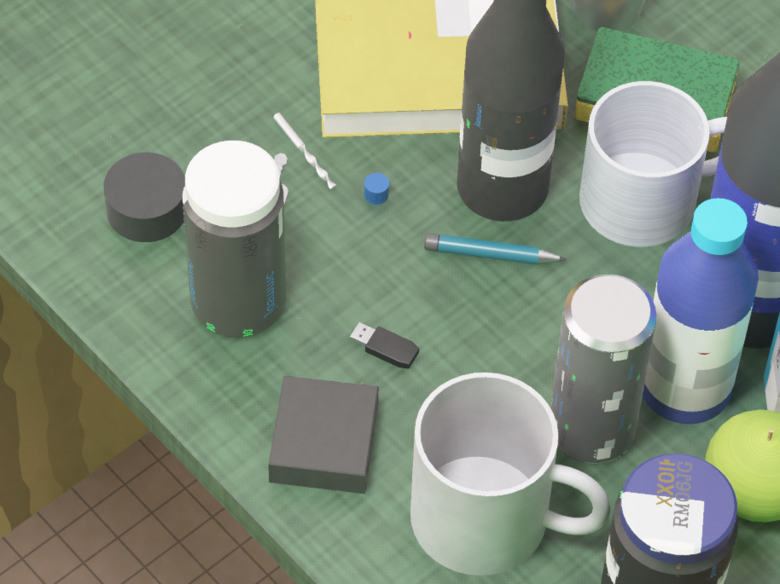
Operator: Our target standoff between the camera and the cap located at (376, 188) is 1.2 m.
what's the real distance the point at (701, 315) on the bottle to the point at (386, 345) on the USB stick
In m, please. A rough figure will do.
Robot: 0.2
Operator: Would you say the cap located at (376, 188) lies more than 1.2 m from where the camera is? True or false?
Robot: true
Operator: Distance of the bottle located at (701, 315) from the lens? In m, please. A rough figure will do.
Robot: 1.6
